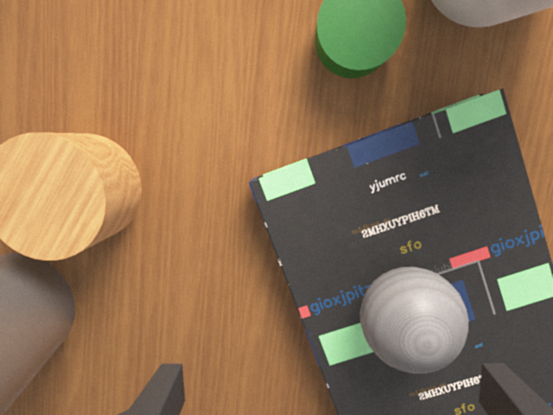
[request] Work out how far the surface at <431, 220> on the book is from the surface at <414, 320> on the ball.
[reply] 2.1 inches.
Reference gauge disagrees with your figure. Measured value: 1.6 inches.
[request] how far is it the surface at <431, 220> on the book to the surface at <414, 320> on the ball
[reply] 1.6 inches.
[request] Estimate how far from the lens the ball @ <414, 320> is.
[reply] 4.5 inches.
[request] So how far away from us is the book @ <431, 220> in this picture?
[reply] 5.5 inches.
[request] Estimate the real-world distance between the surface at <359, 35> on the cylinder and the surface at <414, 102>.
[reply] 1.4 inches.
